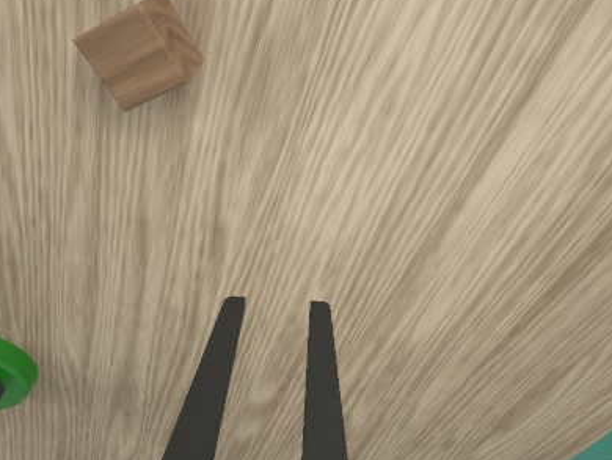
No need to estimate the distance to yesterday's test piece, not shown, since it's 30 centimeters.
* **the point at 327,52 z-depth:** 23.3 centimeters
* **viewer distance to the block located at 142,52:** 20 centimeters
